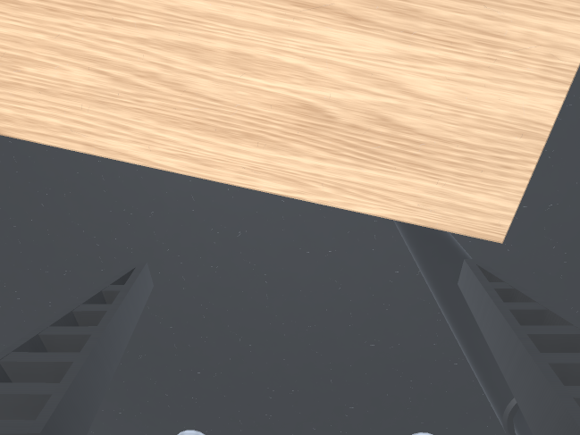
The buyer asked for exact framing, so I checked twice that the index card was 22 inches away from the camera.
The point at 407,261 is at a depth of 44.5 inches.
